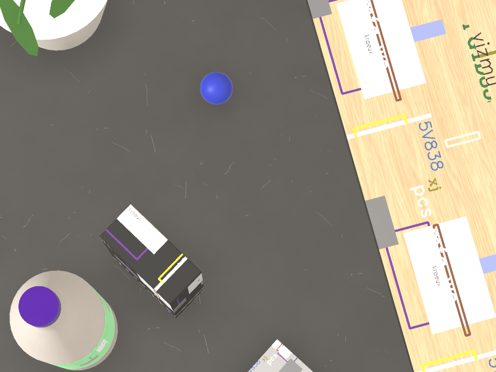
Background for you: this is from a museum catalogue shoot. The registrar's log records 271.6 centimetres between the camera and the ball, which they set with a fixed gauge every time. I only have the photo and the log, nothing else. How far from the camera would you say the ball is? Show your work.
Depth = 271.6 cm (your figure)
No estimate is needed, so the answer is 271.6 cm.
